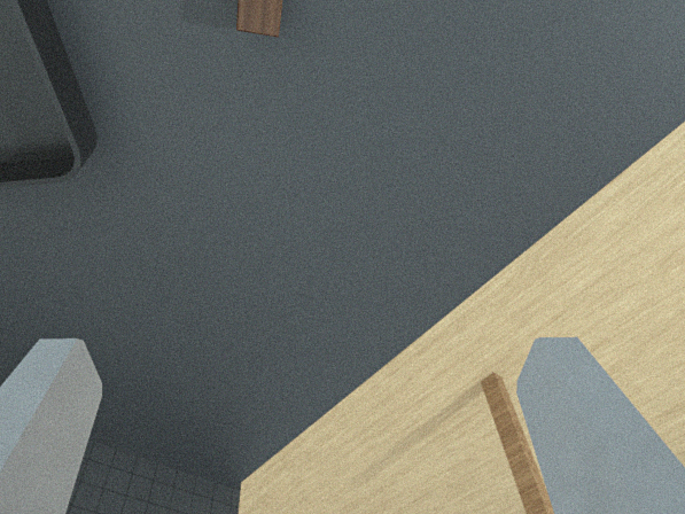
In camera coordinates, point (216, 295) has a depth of 19.5 inches.
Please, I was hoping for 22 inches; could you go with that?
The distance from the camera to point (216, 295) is 19.5 inches.
